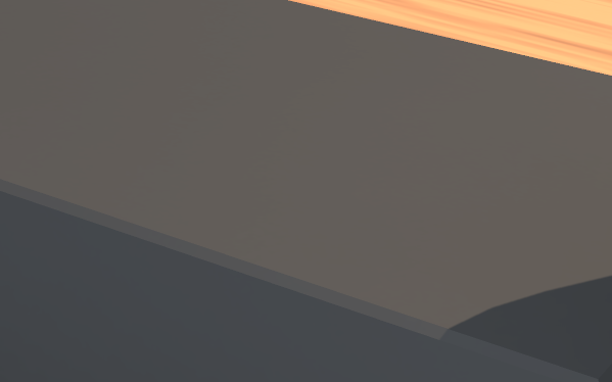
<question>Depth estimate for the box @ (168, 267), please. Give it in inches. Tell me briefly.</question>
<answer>Looks like 5.7 in.</answer>
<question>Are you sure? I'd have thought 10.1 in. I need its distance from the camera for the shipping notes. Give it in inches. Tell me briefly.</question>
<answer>5.7 in from the camera.</answer>
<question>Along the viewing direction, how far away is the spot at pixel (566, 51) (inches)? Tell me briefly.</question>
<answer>The depth is 13.1 in.</answer>
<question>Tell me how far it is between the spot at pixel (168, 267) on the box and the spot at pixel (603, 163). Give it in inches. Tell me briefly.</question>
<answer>That's roughly 1.9 in.</answer>
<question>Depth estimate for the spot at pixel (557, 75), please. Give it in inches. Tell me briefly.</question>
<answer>It's roughly 7.5 in from the lens.</answer>
